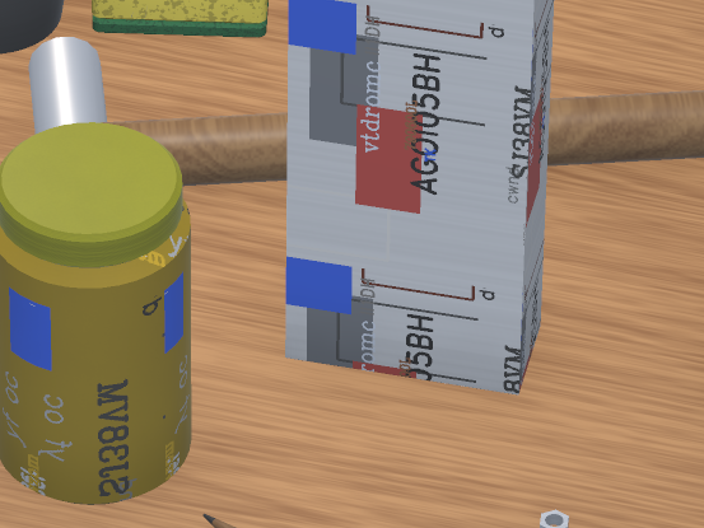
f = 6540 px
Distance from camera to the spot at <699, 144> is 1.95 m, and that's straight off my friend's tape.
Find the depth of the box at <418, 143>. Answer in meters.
~1.83 m

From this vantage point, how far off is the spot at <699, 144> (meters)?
1.95 m

